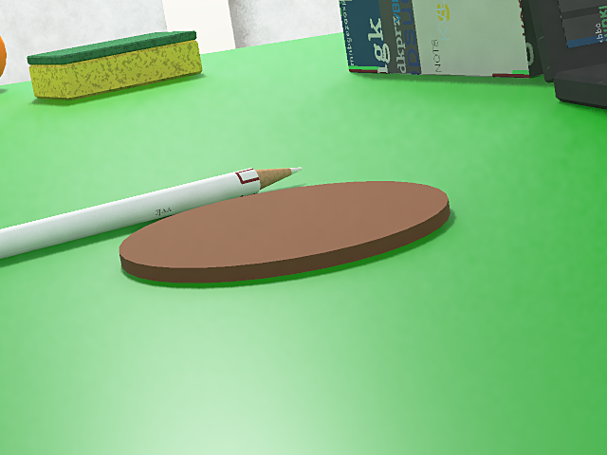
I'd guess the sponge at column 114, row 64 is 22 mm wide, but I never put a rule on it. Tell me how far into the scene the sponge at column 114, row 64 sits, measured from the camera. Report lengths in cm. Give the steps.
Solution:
Actual size ≈ 3.2 cm
Opposite edges: (110, 41), (119, 89)
Size in pixels = √((119 - 110)² + (89 - 41)²) = 49 px
Focal length ≈ 1300 px
Depth = focal length · actual size / size in pixels = 1300 · 3.2 / 49 = 84.9 cm
